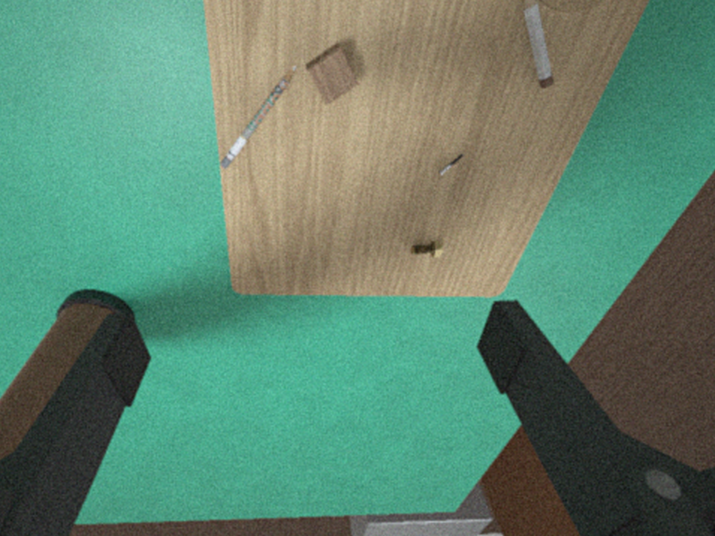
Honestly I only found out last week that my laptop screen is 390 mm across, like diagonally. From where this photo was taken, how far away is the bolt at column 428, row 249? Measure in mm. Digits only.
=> 440
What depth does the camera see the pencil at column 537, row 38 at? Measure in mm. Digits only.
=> 323
